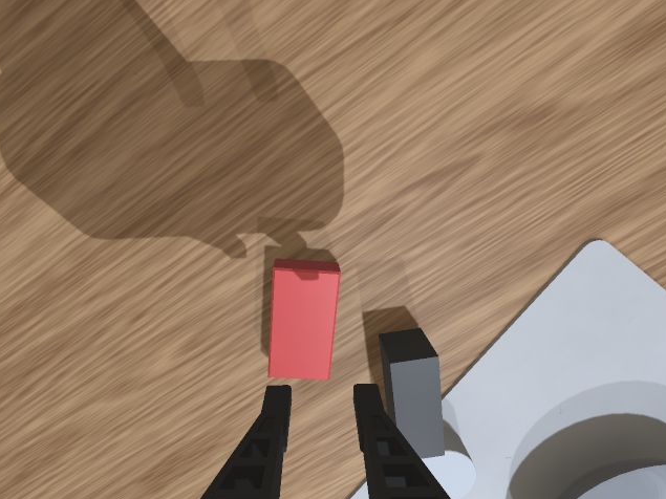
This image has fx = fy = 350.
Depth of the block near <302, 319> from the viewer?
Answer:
Around 20.2 centimeters.
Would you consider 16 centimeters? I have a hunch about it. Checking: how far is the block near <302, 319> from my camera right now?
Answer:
It's roughly 20.2 centimeters from the lens.
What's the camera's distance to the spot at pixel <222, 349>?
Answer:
I'd estimate 22.4 centimeters.
